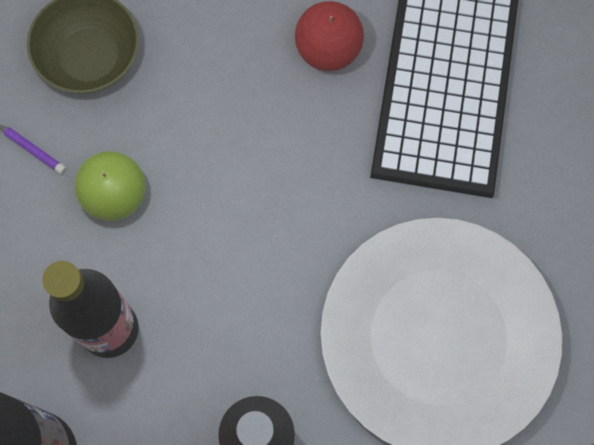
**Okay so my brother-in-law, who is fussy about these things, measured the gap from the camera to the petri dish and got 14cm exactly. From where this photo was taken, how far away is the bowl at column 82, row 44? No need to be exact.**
around 111cm

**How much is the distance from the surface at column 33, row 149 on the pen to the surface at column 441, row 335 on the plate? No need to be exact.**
around 47cm

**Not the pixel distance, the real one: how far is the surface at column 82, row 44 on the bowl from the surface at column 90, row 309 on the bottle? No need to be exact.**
around 37cm

